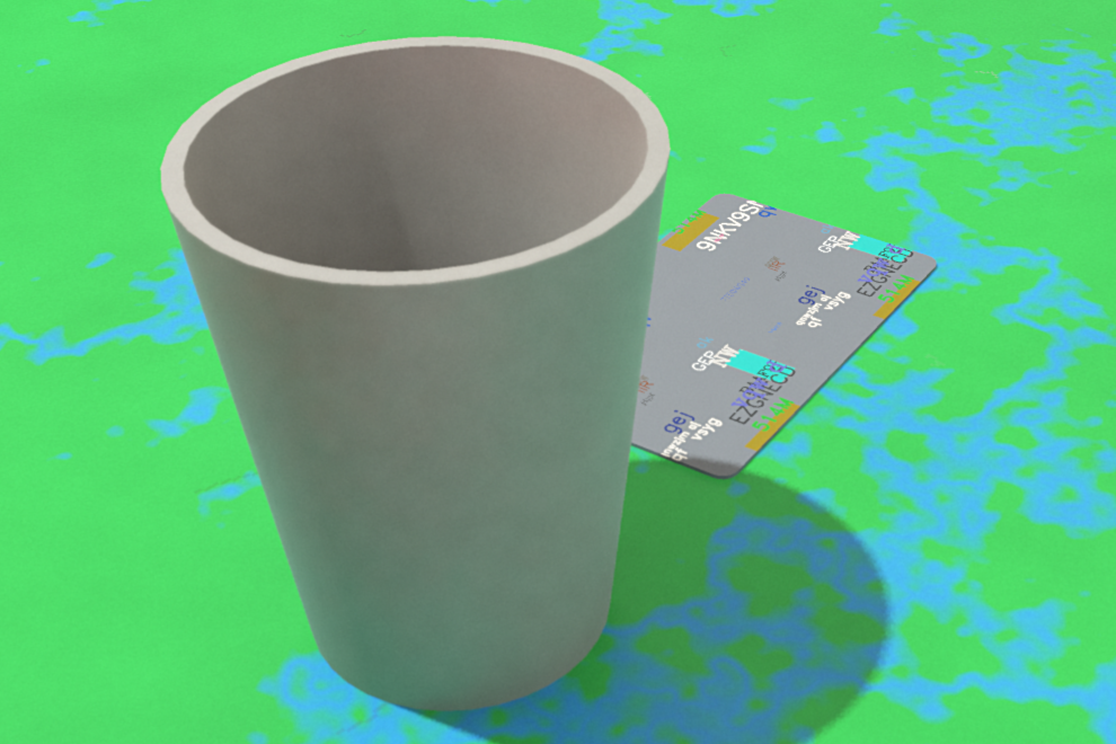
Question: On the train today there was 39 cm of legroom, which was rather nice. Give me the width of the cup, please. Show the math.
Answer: Distance from the camera ~ 26.7 cm
Edges: (245, 433), (650, 296)
Apparent size = sqrt((650 - 245)**2 + (433 - 296)**2) = 428 px
Focal length ~ 1900 px
Physical size = distance from the camera * apparent size / focal length = 26.7 * 428 / 1900 = 6.0 cm
